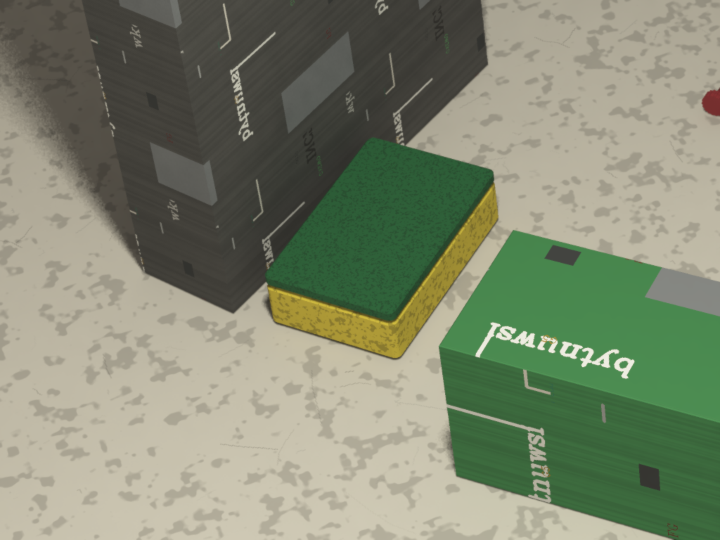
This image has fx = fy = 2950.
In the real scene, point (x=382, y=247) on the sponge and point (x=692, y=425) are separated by 8 inches, point to point.
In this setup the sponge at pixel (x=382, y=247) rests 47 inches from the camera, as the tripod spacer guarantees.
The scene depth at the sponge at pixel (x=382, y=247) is 47 inches.
